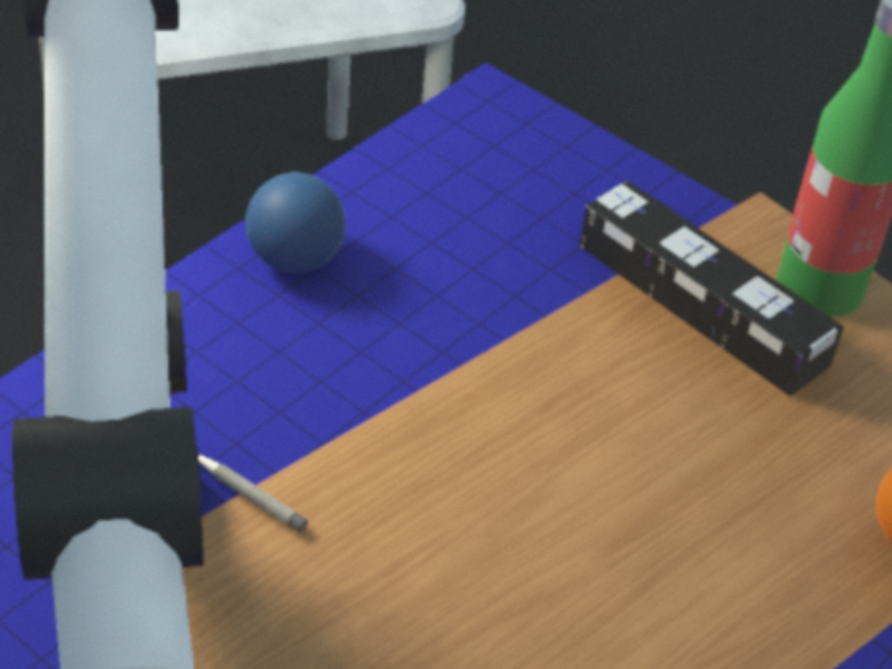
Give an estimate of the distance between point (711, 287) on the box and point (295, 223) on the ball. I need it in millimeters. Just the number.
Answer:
272
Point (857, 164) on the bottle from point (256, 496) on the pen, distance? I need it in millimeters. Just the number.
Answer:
423
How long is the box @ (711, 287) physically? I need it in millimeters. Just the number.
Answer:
192
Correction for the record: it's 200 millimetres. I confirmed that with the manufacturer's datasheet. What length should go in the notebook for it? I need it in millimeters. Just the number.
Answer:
200
